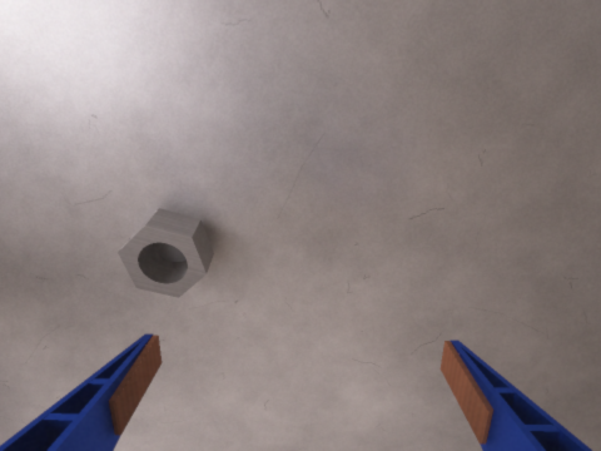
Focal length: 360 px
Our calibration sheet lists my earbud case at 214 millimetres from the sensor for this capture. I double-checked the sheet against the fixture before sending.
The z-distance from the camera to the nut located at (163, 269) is 163 millimetres.
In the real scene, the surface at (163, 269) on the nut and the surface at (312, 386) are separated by 113 millimetres, point to point.
